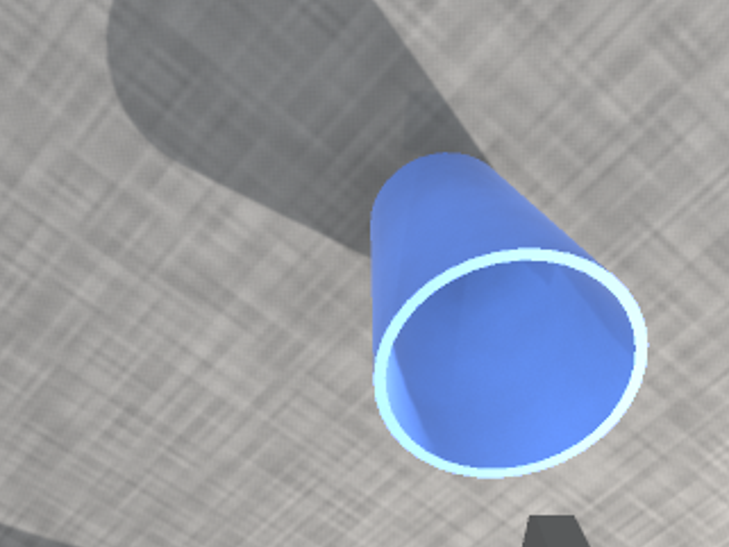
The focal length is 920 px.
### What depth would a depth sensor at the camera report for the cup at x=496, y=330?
11.7 inches.

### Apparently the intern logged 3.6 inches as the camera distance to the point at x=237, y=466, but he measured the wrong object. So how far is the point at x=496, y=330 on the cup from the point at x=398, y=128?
2.9 inches.

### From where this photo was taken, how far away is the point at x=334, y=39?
11.4 inches.

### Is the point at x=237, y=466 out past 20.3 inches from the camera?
No.

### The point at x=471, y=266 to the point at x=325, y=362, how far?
5.2 inches.

